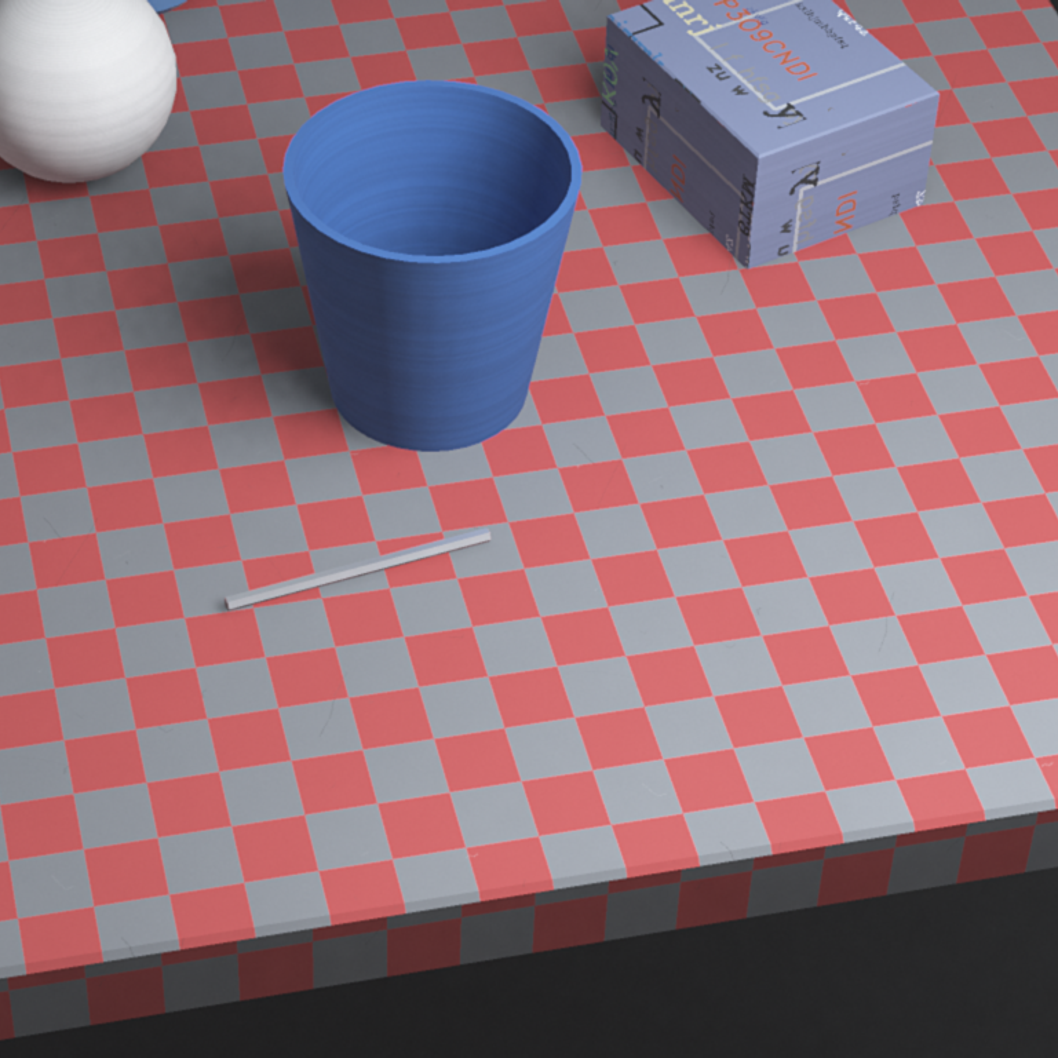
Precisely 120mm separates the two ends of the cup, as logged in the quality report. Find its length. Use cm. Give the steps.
Actual span = 12.0 cm (from the question)
So the length is 12.0 cm.
